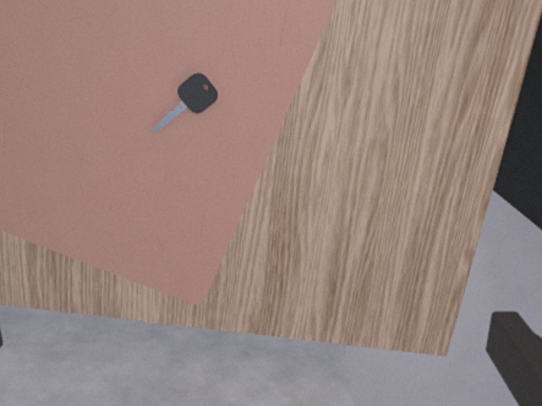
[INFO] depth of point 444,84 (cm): 33.6
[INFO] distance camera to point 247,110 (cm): 34.9
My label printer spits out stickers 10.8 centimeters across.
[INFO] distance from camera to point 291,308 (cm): 39.9
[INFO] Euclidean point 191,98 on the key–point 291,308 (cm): 18.1
